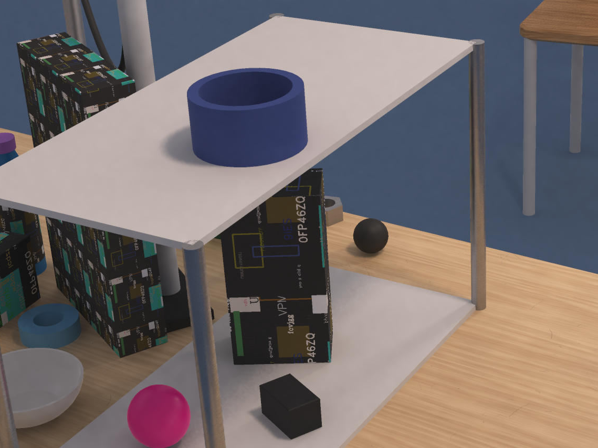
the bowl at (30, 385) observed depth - 1.3 m
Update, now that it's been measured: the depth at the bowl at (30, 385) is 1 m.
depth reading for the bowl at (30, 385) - 1 m
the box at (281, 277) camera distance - 1 m
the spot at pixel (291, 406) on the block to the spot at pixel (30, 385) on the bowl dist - 0.2 m
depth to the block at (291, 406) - 0.9 m
